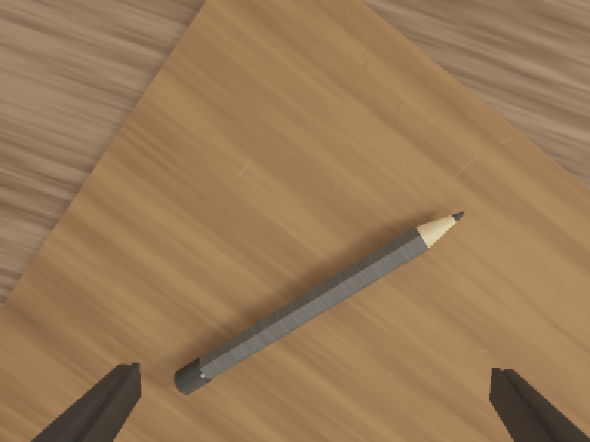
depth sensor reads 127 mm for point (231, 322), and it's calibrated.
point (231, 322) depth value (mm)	127
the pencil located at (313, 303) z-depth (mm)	117
